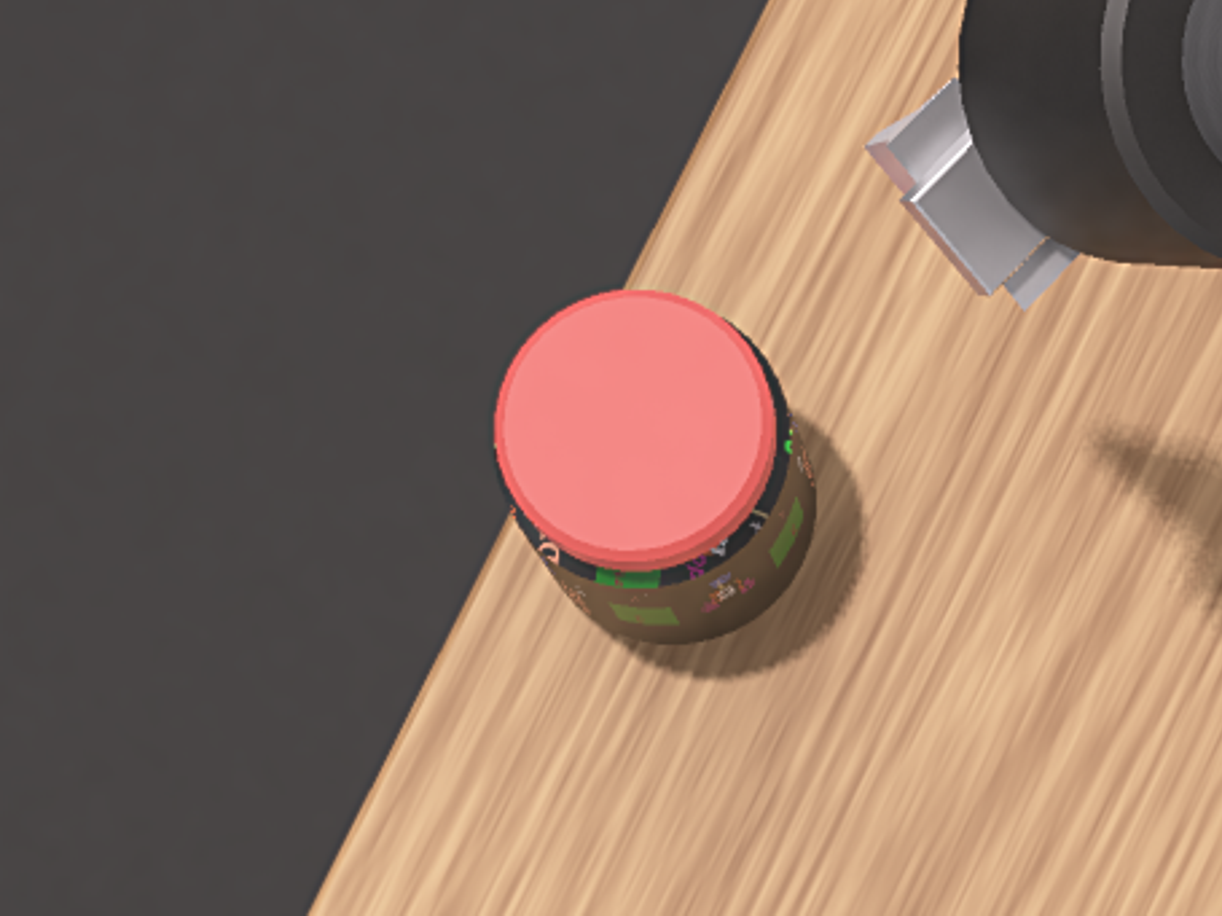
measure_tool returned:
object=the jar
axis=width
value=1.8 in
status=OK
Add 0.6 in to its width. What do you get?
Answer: Going by the figure you gave, it's 2.4 in.
